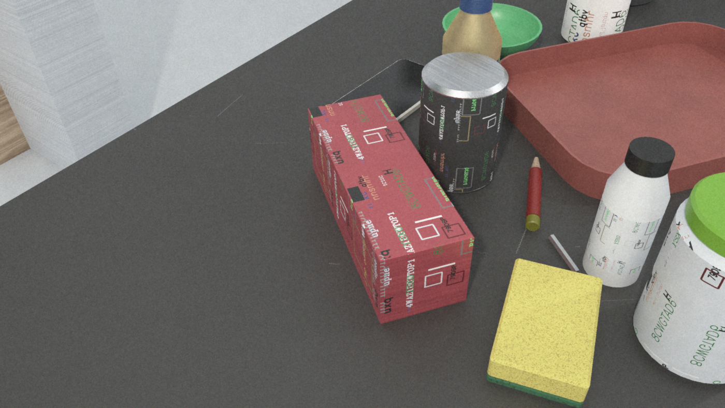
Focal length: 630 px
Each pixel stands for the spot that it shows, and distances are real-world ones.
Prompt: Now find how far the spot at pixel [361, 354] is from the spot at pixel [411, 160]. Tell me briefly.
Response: Roughly 160mm in a straight line.

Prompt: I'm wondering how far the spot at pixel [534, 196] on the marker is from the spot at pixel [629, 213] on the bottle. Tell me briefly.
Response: roughly 121mm

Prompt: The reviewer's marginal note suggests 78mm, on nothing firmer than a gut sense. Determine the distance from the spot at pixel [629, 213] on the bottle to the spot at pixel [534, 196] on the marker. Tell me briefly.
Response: It comes to 121mm.

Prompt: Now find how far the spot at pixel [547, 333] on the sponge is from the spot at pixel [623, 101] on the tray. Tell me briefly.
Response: roughly 361mm

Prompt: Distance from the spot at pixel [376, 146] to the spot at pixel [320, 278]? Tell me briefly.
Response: It's about 119mm.

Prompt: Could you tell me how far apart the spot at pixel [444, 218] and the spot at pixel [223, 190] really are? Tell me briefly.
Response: They're about 237mm apart.

